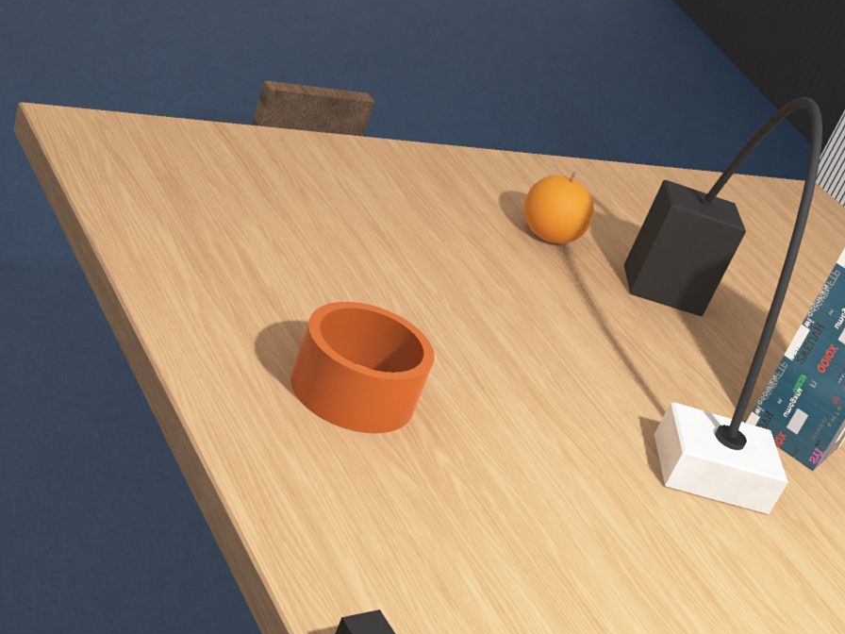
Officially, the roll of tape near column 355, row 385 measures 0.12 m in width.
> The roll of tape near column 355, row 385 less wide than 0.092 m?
nope
